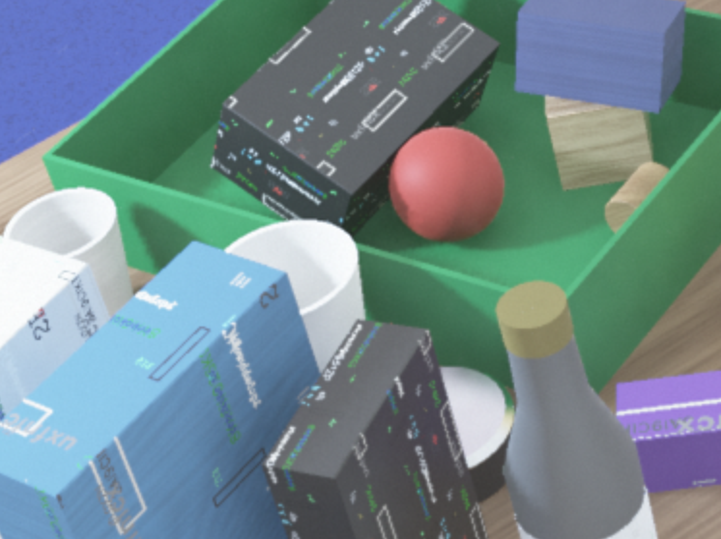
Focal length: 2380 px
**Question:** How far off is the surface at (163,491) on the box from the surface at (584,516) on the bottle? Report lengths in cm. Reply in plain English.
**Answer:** It's about 19 centimetres.

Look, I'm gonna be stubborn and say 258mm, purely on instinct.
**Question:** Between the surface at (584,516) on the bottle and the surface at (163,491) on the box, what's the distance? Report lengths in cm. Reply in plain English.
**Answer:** Estimated: 19 centimetres.

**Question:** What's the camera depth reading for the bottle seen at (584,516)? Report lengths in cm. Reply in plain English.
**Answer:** Its depth is about 103.2 centimetres.

